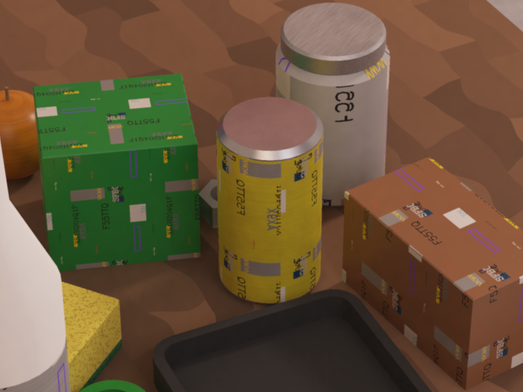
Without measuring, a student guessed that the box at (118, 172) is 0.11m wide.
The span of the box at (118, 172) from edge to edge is 0.1m.
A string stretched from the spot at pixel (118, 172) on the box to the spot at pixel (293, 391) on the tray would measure 0.18m.
